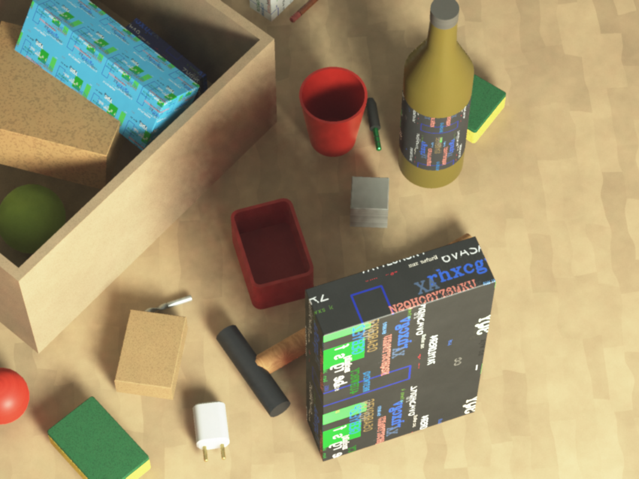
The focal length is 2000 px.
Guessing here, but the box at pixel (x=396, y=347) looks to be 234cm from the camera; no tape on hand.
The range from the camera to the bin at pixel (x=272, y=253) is 227cm.
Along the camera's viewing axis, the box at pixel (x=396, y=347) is 197cm out.
